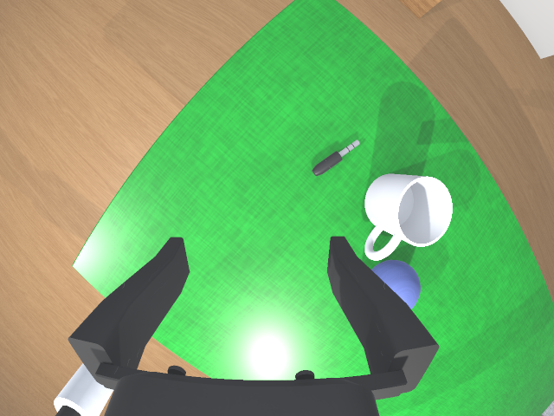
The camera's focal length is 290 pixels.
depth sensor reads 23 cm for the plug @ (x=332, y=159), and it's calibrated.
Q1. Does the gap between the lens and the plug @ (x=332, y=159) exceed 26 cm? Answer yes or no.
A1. No.

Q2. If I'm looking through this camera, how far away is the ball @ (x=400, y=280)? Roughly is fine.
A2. 21 cm.

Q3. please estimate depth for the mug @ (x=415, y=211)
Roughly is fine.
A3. 24 cm.

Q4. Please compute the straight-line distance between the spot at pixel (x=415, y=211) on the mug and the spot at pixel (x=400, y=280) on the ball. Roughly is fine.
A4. 7 cm.

